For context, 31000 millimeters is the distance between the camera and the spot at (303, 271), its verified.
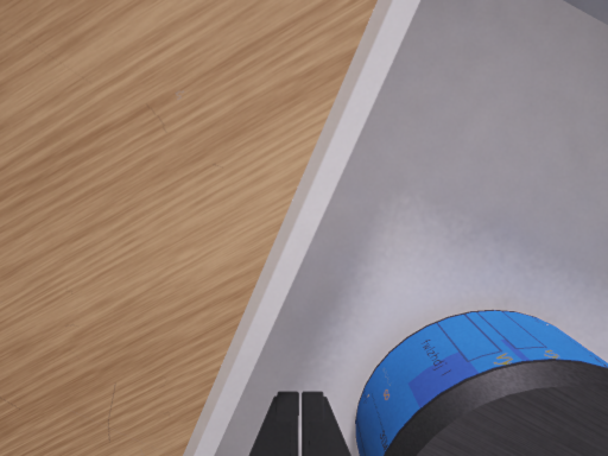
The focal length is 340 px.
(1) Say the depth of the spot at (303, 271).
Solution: It looks closer to 110 millimeters, so I'd double-check that 31000 millimeters.
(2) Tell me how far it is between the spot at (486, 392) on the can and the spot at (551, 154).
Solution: 72 millimeters.
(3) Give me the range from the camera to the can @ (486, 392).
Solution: 83 millimeters.
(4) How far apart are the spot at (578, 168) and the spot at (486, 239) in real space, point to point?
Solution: 34 millimeters.
